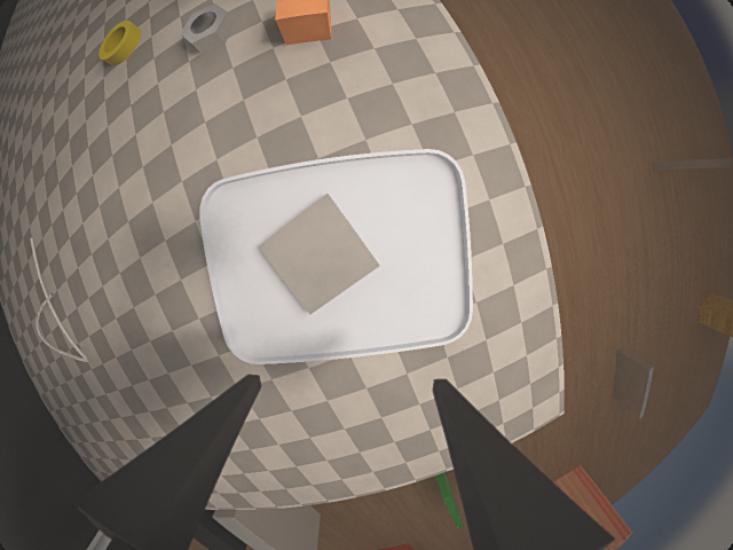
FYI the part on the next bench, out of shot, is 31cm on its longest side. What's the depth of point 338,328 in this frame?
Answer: 20.6cm.
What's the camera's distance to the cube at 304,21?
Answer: 13.6cm.
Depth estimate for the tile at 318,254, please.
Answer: 18.5cm.
